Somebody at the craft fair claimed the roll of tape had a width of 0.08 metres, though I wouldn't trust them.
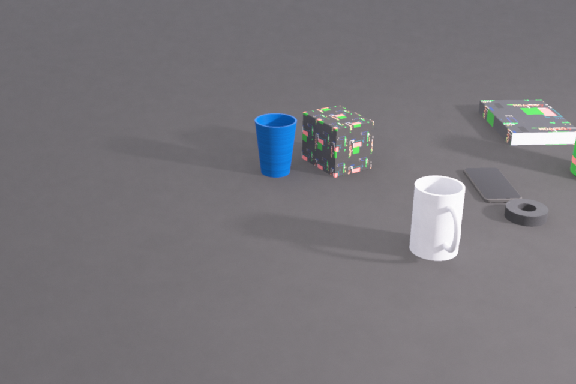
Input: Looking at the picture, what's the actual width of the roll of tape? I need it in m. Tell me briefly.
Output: Close to 0.07 metres.
